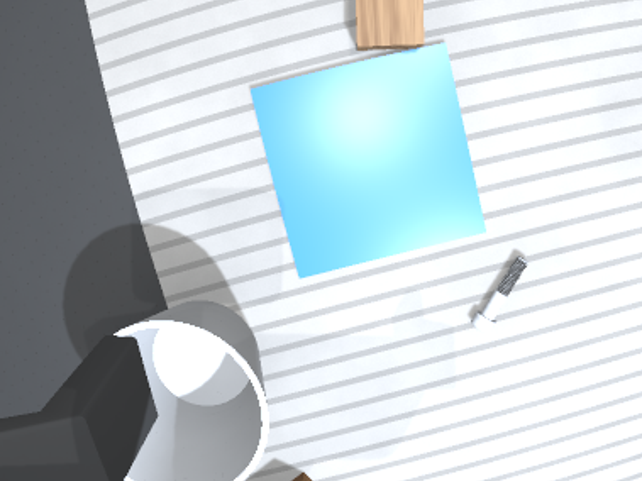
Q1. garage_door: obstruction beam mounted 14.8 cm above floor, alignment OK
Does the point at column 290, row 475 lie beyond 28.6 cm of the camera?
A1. Yes.

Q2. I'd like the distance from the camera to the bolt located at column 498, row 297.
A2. 36.7 cm.

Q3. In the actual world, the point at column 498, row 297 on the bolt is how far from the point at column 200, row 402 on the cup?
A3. 17.6 cm.

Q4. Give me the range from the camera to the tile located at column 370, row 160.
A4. 36.2 cm.

